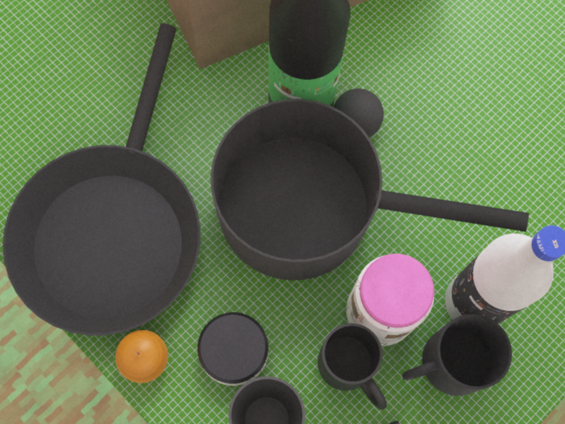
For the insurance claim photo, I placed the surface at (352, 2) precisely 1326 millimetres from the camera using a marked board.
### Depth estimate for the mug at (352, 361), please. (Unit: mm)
1177

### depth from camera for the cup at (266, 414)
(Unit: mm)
1155

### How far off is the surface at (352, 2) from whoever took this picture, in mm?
1326

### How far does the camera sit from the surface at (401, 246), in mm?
1230

